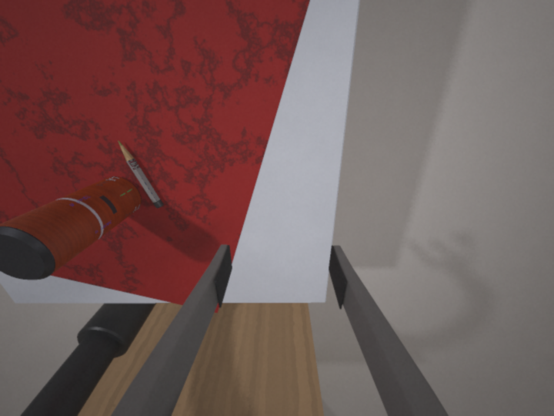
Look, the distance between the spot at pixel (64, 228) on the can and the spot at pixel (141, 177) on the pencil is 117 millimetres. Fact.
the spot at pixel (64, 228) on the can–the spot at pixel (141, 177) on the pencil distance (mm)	117
